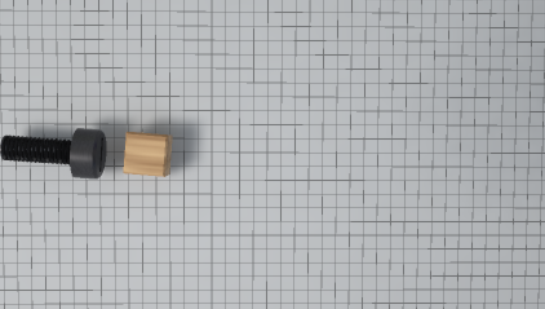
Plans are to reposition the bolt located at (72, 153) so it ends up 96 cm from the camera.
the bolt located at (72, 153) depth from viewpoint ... 33.4 cm.
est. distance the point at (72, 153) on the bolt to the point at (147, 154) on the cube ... 4.3 cm.
